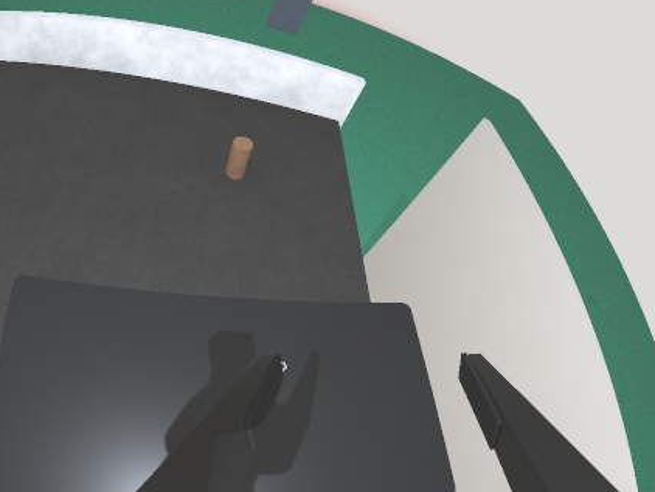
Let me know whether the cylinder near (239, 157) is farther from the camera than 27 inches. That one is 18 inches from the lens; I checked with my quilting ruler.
nope
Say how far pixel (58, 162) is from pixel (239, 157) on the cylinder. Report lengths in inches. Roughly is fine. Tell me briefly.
I get 11 inches.
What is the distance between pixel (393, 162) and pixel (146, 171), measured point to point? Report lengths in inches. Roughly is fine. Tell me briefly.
I get 79 inches.
